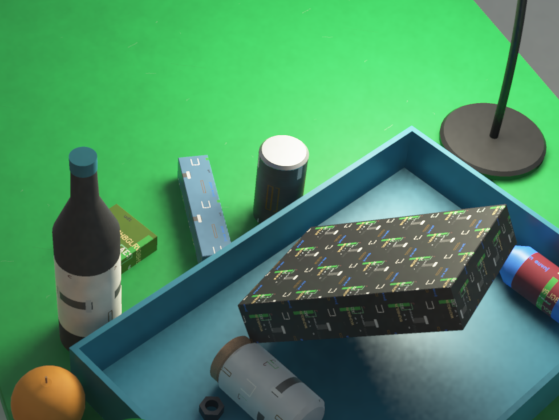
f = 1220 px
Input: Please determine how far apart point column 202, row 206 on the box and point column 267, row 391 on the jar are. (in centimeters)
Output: 33
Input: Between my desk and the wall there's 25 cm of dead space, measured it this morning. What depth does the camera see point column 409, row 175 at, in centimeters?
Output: 175
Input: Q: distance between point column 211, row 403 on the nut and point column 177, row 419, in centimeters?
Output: 4
